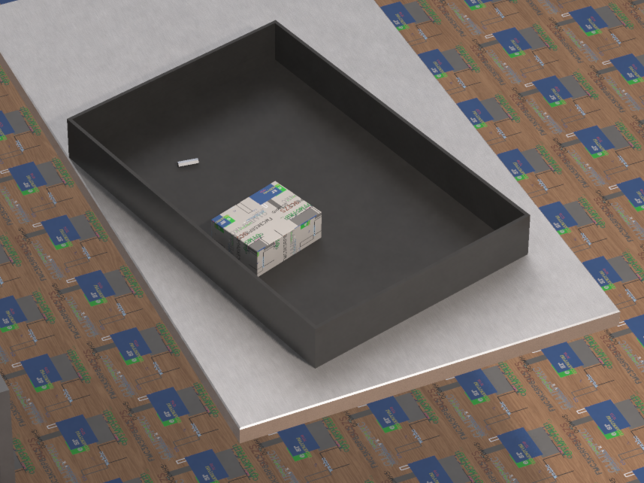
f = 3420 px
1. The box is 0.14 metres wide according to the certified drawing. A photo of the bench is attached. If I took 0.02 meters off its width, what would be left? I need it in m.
That would be 0.12 meters.
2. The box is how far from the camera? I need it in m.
5.06 meters from the camera.
